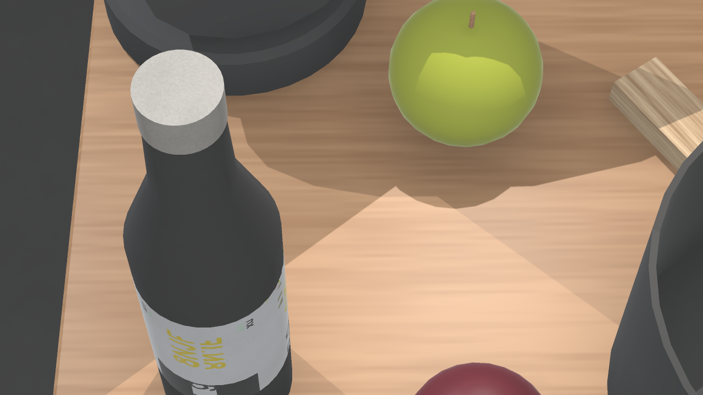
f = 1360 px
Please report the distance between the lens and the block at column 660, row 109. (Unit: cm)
69.6 centimeters
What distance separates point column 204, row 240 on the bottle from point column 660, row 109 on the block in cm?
30.5 centimeters
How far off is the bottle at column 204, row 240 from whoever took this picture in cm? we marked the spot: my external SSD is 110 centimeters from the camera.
48.4 centimeters
